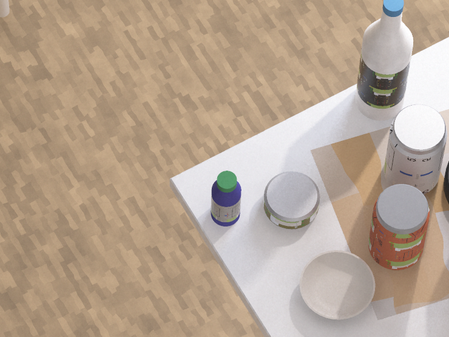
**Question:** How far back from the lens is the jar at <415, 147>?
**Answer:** Approx. 13.4 ft

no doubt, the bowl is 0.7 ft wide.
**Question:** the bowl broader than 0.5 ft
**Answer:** Yes

